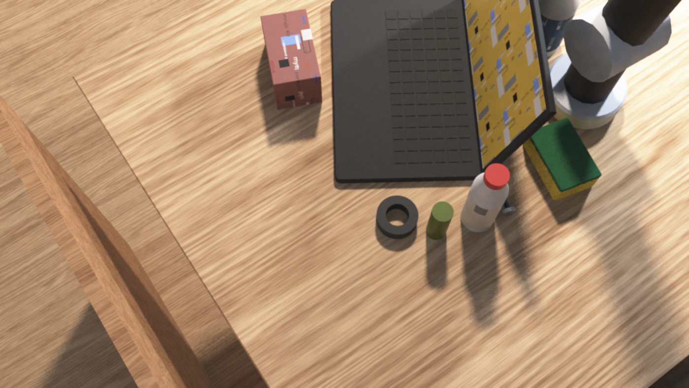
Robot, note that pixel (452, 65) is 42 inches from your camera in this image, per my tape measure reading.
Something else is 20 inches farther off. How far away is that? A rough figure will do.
62 inches.

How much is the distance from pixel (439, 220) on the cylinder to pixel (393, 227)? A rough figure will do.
3 inches.

